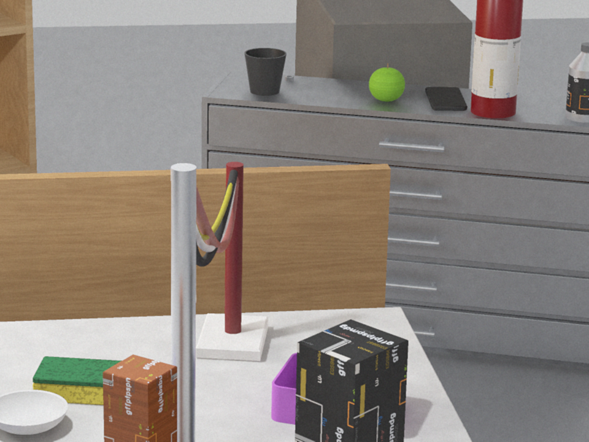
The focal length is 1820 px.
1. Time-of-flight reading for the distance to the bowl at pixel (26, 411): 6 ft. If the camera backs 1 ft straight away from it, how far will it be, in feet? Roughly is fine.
7 ft.
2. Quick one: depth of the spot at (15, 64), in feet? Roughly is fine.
9 ft.
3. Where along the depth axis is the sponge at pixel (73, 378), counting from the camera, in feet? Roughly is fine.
6 ft.
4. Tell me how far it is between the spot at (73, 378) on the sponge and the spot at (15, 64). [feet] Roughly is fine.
3 ft.
